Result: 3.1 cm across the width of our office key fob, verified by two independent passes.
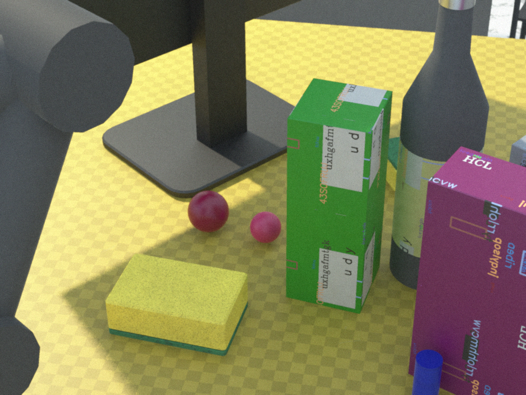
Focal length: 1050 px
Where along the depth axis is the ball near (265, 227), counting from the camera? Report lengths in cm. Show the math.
Actual span ≈ 3.1 cm
Edge pixels: (250, 227), (281, 227)
Span in the image = 281 − 250 = 31 px
Depth = focal length × actual span ÷ span in the image = 1050 × 3.1 ÷ 31 = 105.0 cm
